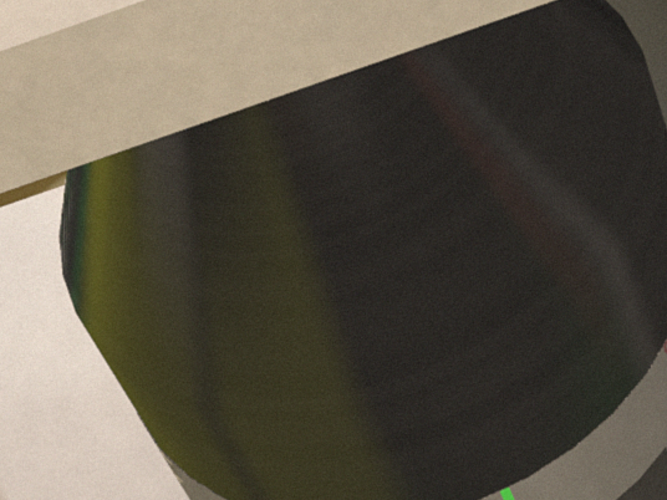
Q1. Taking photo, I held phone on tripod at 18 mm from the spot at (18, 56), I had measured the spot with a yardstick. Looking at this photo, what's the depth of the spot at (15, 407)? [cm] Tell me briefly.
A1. Approximately 43.4 centimeters.

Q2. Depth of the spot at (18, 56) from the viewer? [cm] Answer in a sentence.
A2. About 18.2 centimeters, going by the photo. Is 18 mm a typo?

